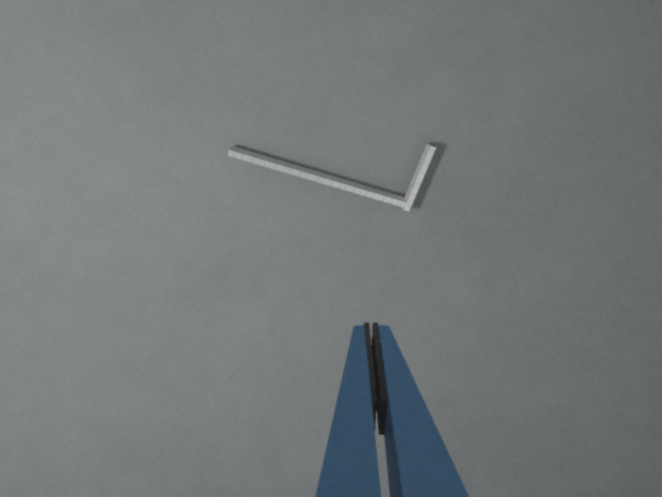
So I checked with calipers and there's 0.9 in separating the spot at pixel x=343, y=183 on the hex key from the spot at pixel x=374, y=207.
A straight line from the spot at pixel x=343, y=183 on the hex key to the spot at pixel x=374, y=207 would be 0.9 in long.
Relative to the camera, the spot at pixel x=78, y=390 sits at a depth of 13.8 in.
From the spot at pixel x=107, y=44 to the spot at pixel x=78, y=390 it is 8.3 in.
